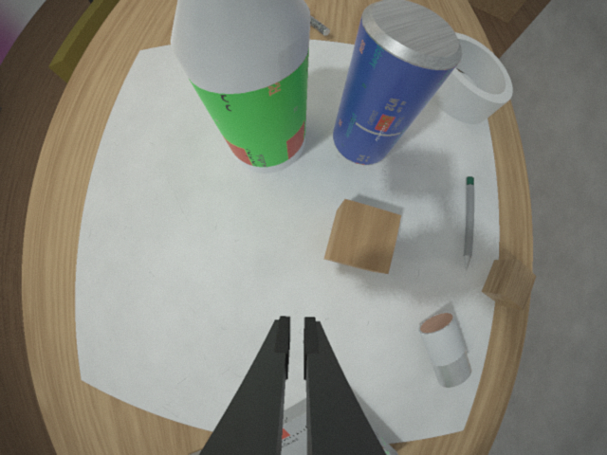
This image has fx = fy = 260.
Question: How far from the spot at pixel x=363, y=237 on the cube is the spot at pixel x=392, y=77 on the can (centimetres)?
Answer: 10.1 centimetres

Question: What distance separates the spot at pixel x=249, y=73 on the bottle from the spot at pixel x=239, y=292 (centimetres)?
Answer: 16.3 centimetres

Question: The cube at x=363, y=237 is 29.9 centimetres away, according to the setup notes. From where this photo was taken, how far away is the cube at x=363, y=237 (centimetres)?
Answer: 29.9 centimetres

